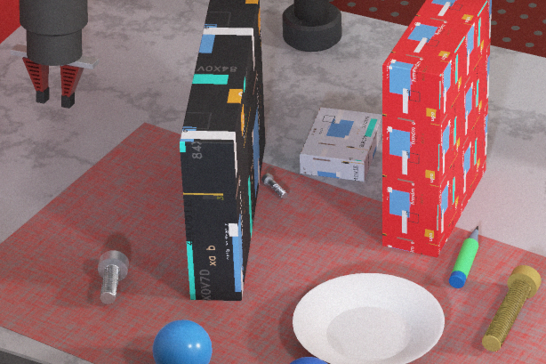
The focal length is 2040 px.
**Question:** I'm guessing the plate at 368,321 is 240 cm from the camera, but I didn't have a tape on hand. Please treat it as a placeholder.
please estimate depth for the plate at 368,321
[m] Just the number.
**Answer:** 2.01

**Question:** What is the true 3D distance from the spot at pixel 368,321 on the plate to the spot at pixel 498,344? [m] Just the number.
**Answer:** 0.14

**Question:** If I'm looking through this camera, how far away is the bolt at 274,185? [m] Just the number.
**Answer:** 2.2

